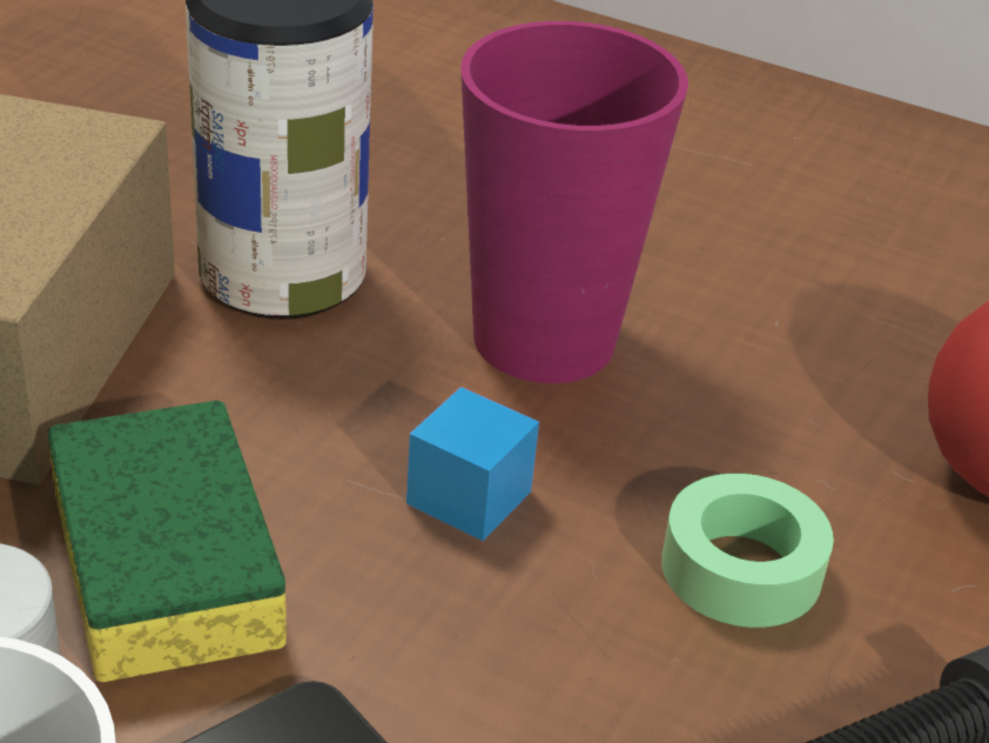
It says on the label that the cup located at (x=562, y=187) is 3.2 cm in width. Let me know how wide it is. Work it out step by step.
Actual span = 3.2 cm (your figure)
There's nothing to calculate: the width is 3.2 cm.
